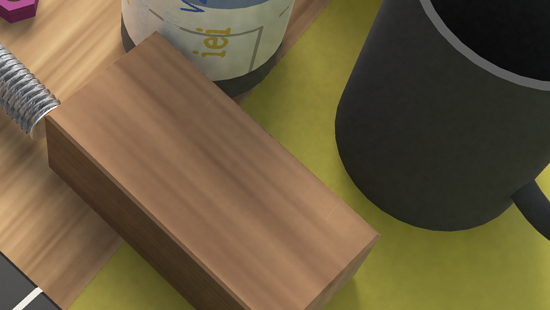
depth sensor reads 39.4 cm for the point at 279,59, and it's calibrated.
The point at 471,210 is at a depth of 35.7 cm.
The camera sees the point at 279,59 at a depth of 39.4 cm.
